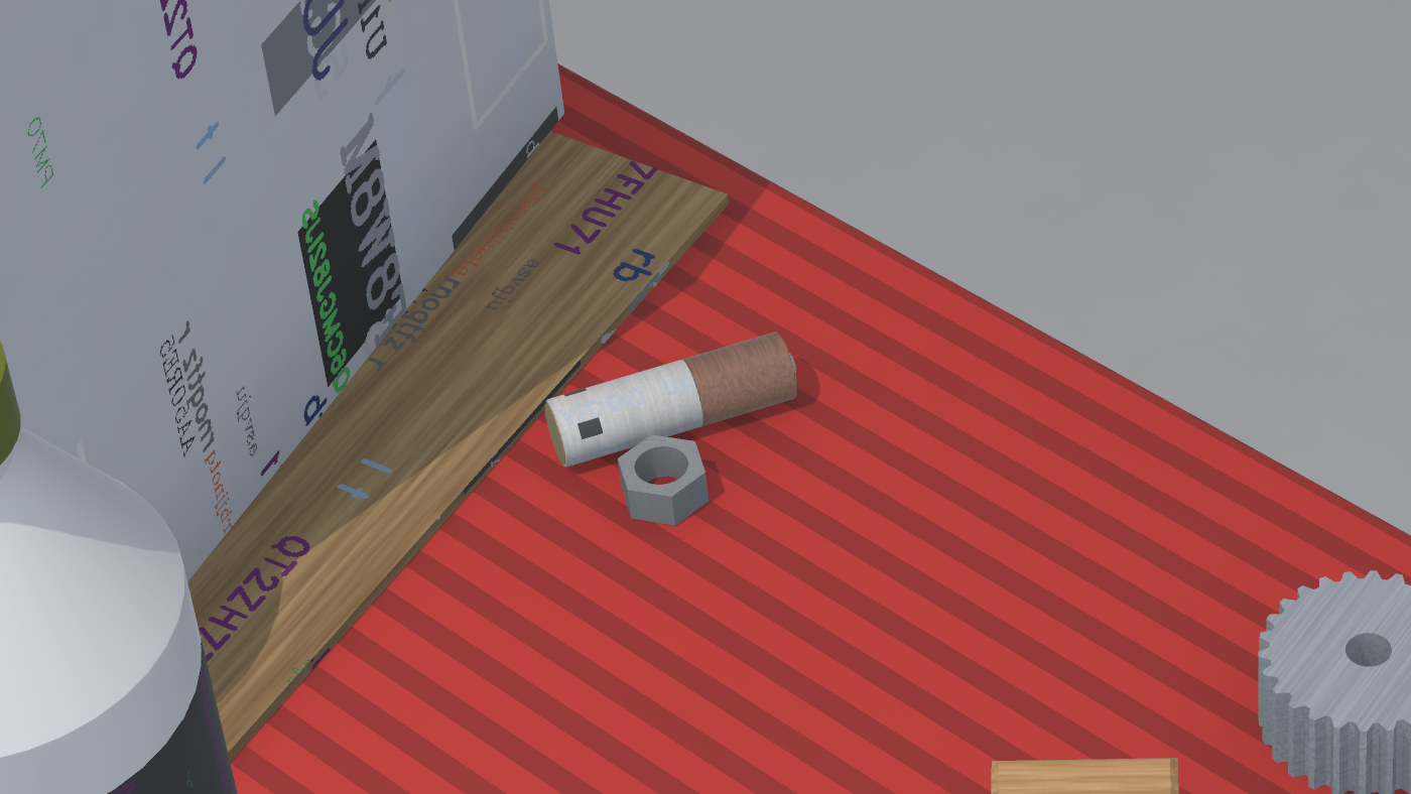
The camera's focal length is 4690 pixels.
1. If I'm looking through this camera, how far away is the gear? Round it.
Approx. 87 cm.
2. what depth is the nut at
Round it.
Approx. 95 cm.
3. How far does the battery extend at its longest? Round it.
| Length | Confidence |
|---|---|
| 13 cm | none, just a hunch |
Approx. 5 cm.
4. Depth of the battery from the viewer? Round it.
Approx. 95 cm.
